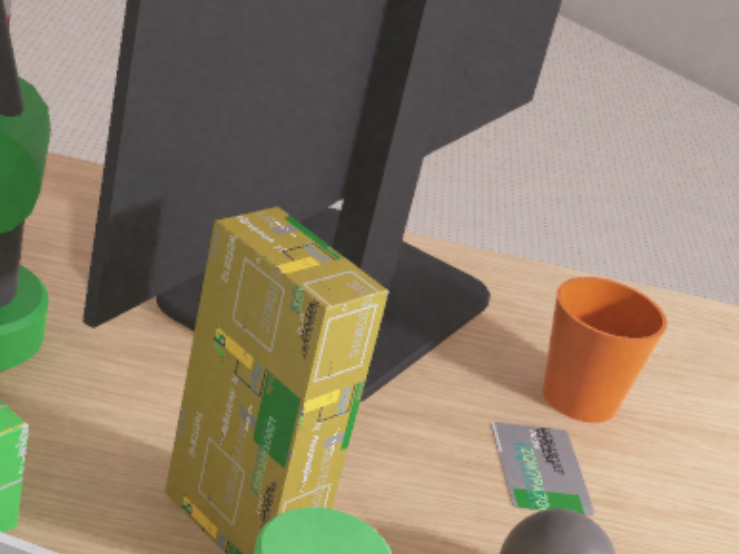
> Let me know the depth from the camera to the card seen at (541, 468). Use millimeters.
891 millimeters.
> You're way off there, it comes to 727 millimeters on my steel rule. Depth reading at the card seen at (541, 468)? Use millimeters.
727 millimeters.
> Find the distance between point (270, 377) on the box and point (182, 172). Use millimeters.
107 millimeters.
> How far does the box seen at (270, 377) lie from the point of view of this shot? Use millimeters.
572 millimeters.
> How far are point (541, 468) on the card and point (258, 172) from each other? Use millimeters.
215 millimeters.
